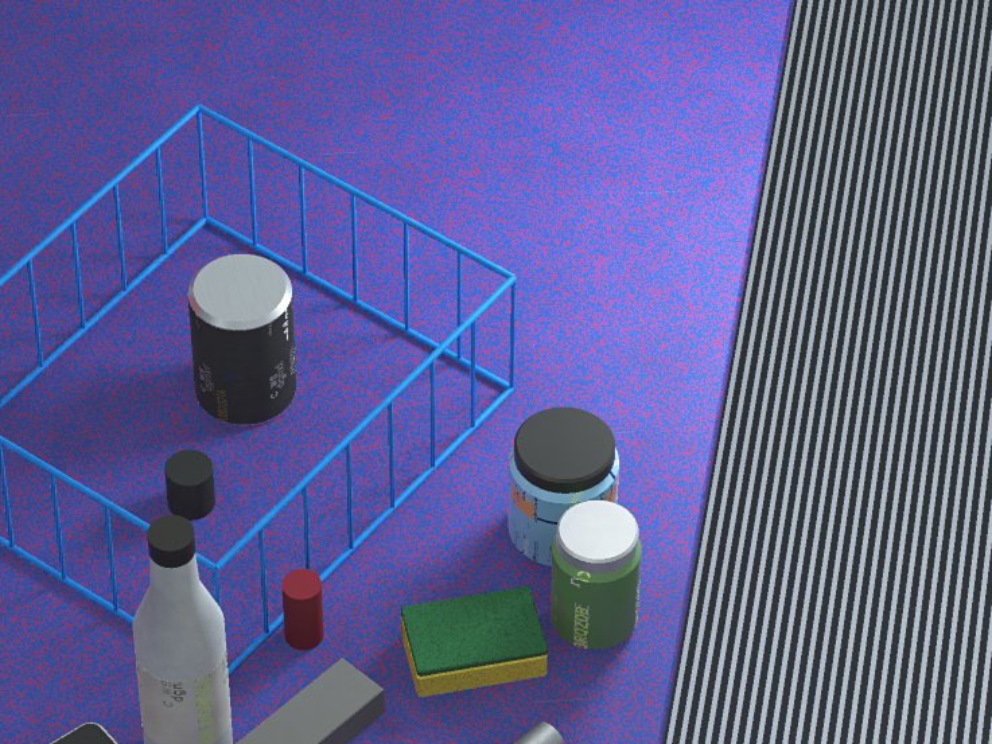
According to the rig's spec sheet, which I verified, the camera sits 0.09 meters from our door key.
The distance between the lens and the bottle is 2.64 meters.
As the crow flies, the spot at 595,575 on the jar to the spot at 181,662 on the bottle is 0.3 meters.
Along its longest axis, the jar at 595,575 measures 0.11 meters.
